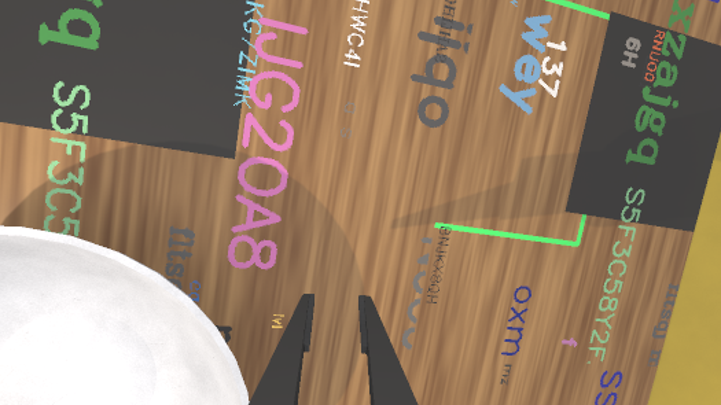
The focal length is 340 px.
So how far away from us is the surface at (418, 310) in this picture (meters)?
about 0.207 meters
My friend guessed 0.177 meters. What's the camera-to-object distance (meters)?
about 0.207 meters
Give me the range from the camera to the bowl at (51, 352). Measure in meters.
about 0.151 meters
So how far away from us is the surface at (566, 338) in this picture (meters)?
about 0.239 meters
